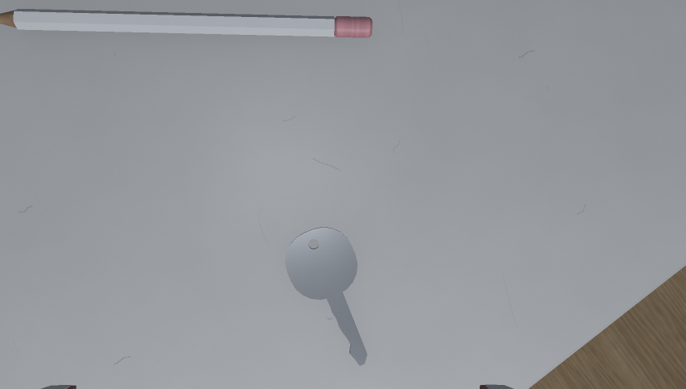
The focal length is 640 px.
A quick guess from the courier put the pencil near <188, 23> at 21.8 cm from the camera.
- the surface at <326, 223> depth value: 25.1 cm.
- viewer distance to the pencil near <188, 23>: 24.1 cm.
